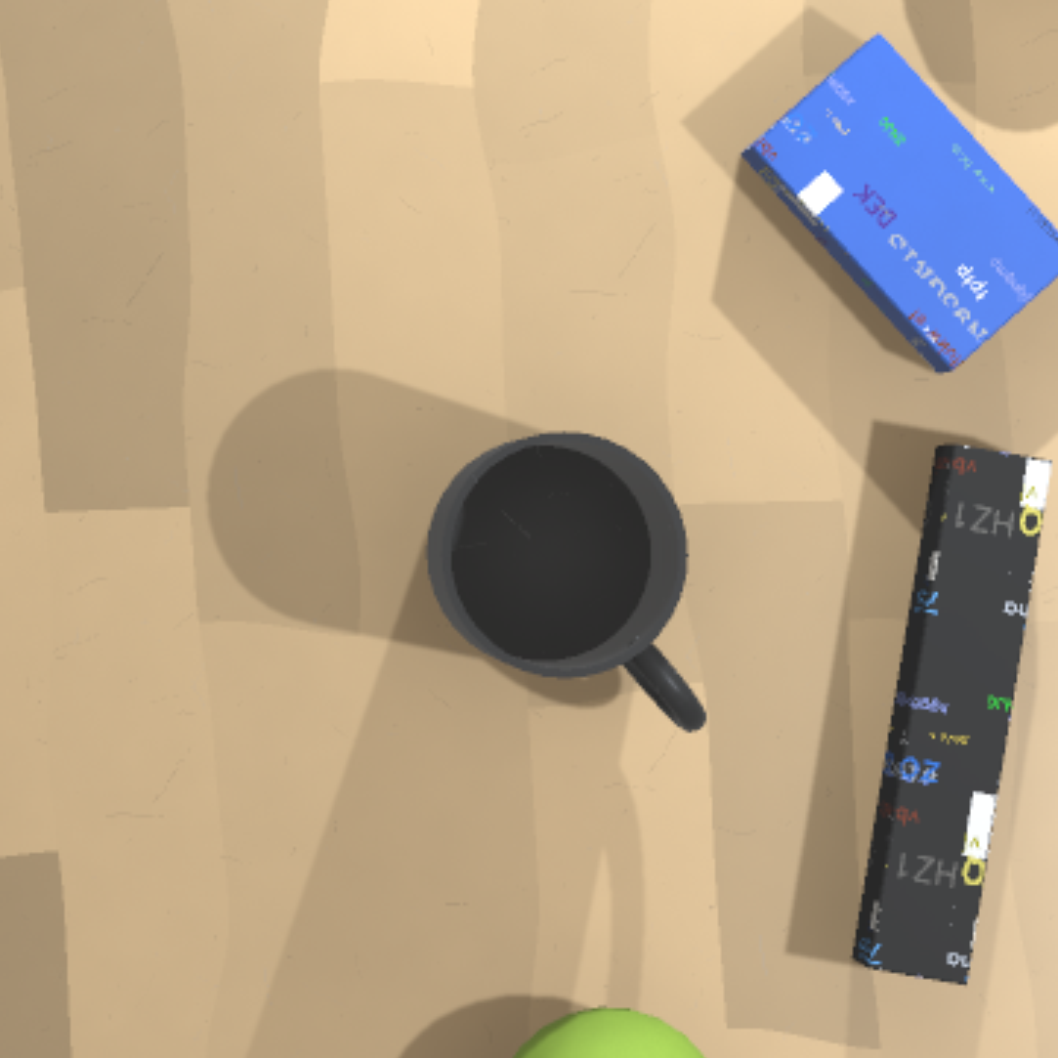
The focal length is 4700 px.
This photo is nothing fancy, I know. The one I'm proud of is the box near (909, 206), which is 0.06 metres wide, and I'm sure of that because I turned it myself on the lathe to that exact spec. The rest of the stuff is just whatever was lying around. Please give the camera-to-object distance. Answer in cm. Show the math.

Actual size = 6.0 cm (as stated)
Opposite edges: (841, 267), (978, 143)
Apparent size = √((978 − 841)² + (267 − 143)²) = 185 px
Depth = focal length × actual size / apparent size = 4700 × 6.0 / 185 = 152.4 cm
